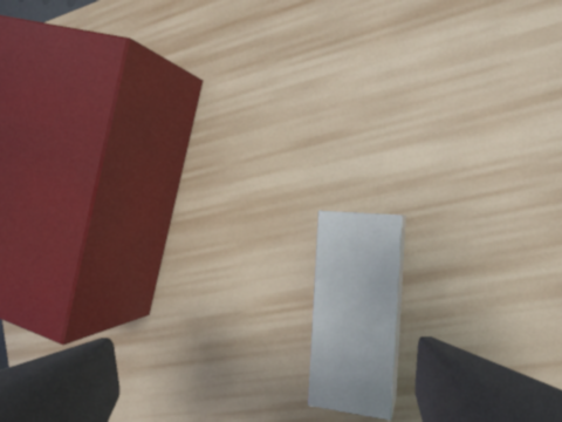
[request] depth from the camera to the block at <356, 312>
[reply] about 5.6 inches
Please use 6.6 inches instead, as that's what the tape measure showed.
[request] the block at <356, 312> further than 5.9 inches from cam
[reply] yep
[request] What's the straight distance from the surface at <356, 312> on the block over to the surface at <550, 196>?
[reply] about 3.4 inches
